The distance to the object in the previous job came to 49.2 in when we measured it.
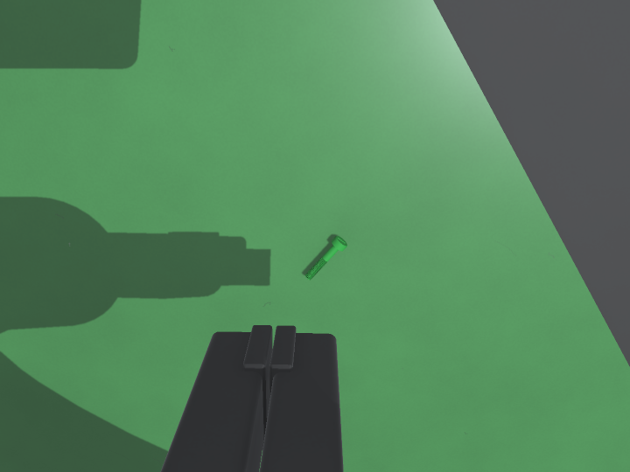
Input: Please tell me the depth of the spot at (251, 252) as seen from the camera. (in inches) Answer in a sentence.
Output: The camera is 7.4 in from the spot at (251, 252).
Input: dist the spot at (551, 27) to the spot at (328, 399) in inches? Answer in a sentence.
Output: I'd say 5.1 in.
